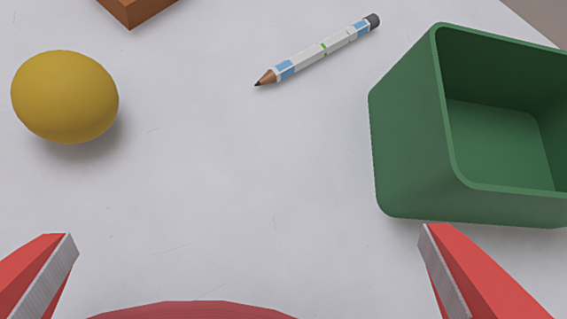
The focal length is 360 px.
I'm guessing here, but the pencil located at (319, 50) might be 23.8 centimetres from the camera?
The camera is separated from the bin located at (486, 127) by 24.1 centimetres.
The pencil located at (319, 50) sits 21.5 centimetres from the camera.
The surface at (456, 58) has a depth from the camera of 19.9 centimetres.
